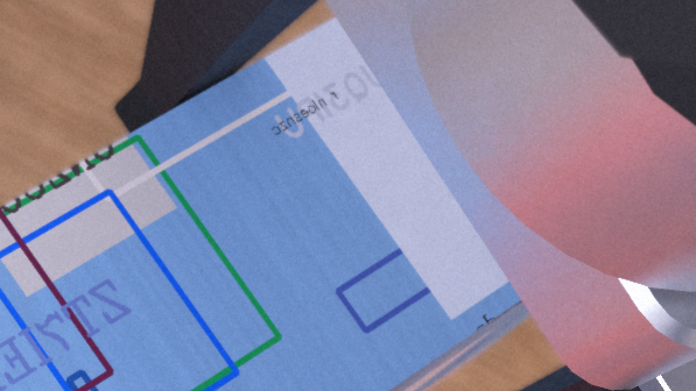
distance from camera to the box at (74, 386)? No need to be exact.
40 cm
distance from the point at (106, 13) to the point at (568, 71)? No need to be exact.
178 cm
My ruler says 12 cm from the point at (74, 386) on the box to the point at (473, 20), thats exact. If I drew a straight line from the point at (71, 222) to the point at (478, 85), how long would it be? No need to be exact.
12 cm
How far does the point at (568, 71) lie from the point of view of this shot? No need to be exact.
29 cm
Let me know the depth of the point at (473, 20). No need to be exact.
31 cm
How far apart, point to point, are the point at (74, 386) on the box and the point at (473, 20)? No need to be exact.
12 cm
